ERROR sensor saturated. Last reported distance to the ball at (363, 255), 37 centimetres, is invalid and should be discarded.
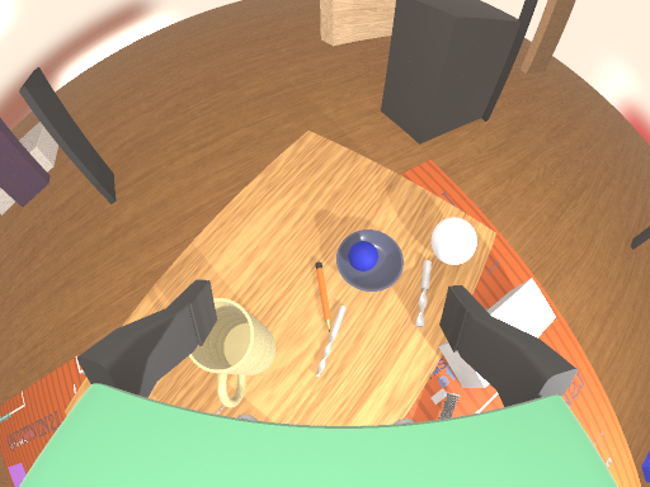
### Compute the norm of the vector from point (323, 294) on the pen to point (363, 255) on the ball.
approx. 7 centimetres

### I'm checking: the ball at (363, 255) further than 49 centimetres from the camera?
no

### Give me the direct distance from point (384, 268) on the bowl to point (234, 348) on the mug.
approx. 23 centimetres

